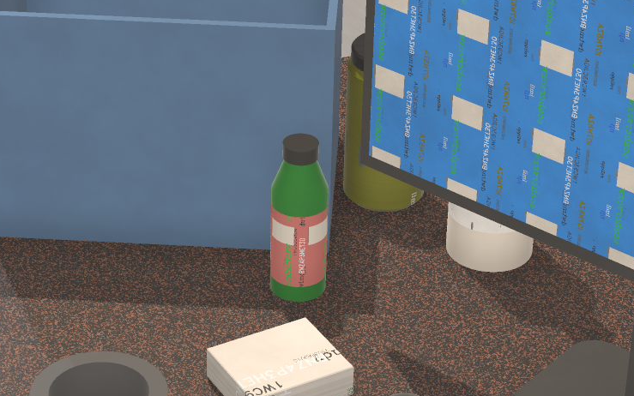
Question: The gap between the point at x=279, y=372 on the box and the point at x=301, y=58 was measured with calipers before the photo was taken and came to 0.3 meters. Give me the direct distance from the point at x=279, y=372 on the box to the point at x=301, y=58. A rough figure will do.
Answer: 0.3 meters

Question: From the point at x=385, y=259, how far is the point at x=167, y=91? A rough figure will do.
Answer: 0.3 meters

